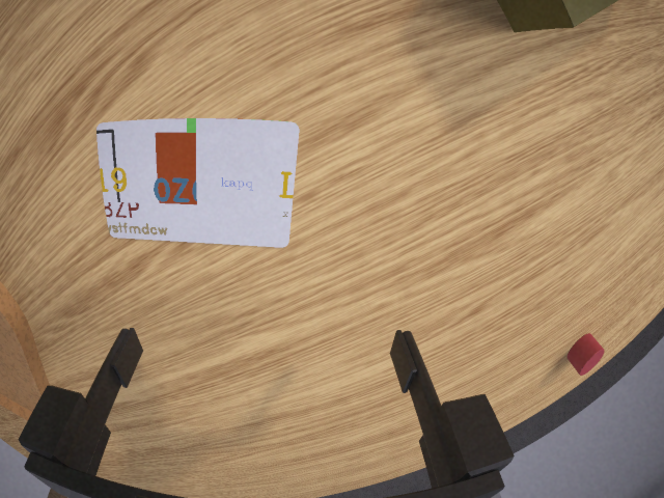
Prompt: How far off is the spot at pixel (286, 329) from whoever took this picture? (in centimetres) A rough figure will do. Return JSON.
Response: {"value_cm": 16}

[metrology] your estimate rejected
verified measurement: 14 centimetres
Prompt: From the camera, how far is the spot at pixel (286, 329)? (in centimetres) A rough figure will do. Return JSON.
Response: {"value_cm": 14}

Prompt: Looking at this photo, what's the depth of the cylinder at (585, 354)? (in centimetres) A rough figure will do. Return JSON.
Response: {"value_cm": 19}

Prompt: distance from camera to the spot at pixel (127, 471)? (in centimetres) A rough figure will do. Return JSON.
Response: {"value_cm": 23}

